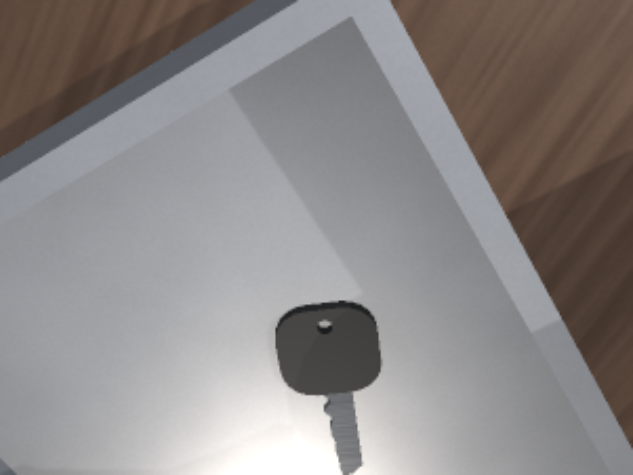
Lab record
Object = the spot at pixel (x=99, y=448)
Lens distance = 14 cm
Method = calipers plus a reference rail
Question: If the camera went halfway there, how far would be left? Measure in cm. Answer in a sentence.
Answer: That comes to 7 centimeters.

